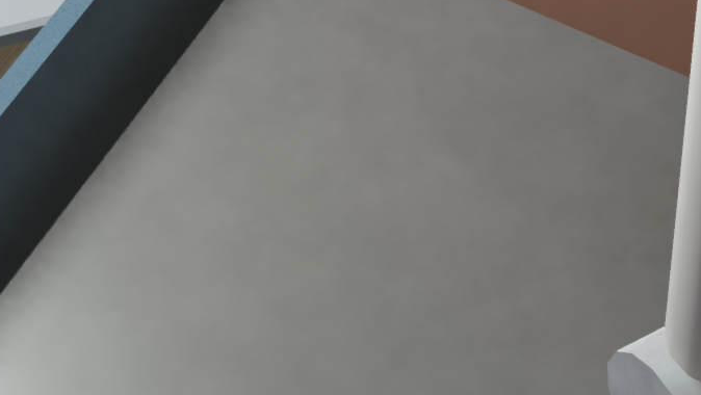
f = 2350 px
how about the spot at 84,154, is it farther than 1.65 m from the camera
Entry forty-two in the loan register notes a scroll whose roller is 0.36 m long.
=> Yes.
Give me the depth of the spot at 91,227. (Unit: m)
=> About 1.91 m.
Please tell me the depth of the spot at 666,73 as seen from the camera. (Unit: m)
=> About 2.02 m.
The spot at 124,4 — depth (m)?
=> About 1.96 m.
